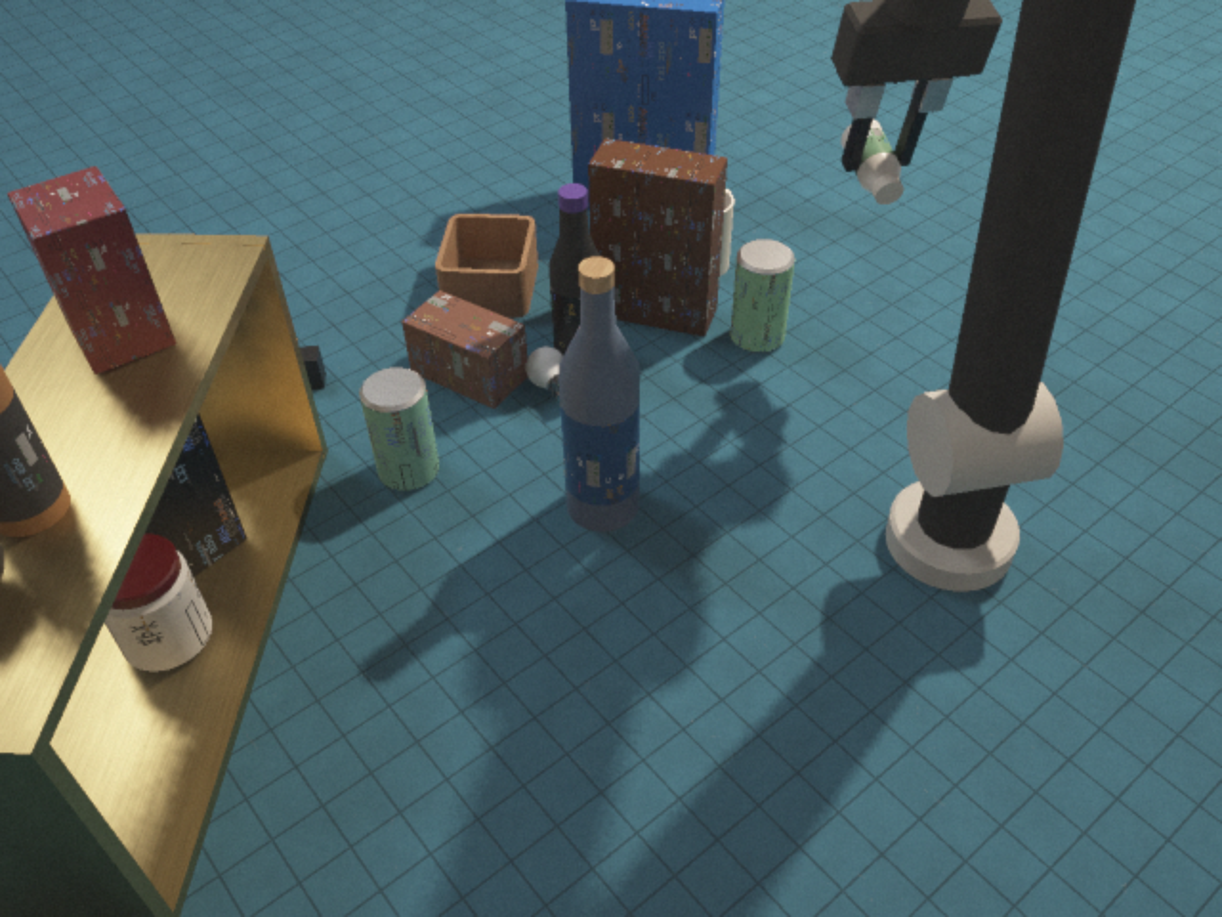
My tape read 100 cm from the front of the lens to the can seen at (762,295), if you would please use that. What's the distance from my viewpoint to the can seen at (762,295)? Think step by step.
Distance from the camera ≈ 100.0 cm, as given
So the depth is 100.0 cm.
